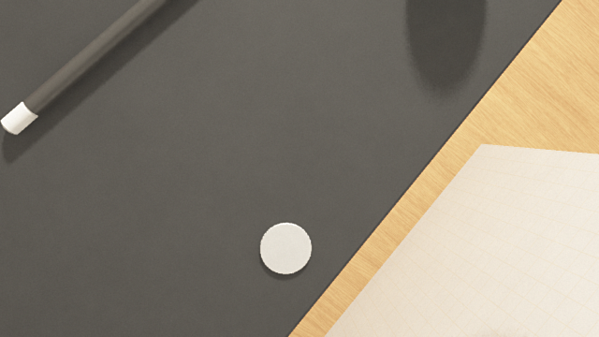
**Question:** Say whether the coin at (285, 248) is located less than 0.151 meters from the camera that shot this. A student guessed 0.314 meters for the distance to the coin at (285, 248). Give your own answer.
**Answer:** no

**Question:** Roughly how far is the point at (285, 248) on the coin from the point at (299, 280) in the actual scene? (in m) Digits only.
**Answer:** 0.019

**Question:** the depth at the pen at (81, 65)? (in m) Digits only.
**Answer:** 0.217

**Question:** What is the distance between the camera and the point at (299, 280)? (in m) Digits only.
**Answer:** 0.245

